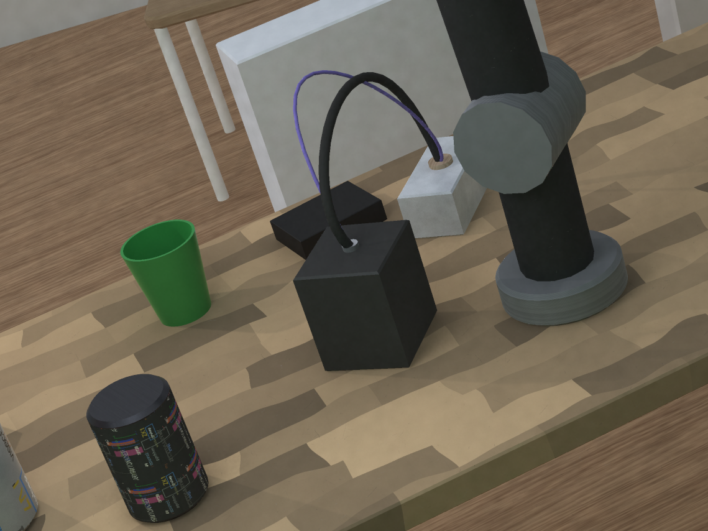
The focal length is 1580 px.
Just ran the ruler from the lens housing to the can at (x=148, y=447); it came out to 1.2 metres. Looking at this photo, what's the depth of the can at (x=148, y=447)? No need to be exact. 1.2 metres.
